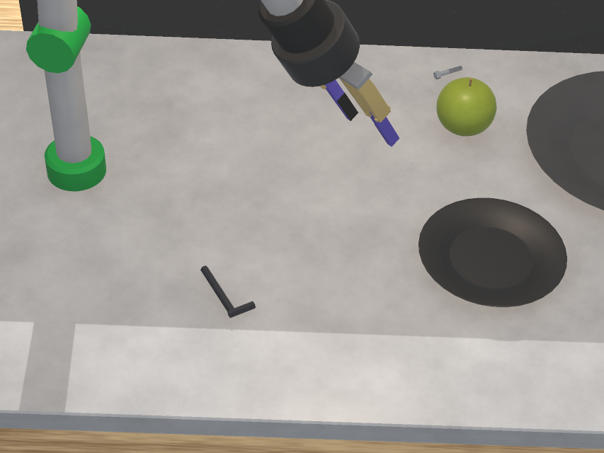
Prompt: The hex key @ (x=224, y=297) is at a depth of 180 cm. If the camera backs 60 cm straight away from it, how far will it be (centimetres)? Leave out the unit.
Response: 240

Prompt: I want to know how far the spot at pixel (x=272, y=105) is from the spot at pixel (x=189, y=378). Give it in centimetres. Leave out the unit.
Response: 57.4

